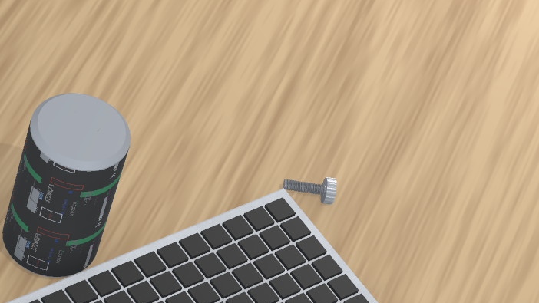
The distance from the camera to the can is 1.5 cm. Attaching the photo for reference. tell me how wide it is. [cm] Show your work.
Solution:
1.5 cm can't be right, so I'll go by the picture.
Distance from the camera: about 150.3 cm
Edge pixels: (17, 171), (113, 199)
Apparent span = sqrt((113 - 17)^2 + (199 - 171)^2) = 100 px
Focal length: about 2290 px
True span = distance from the camera * apparent span / focal length = 150.3 * 100 / 2290 = 6.6 cm
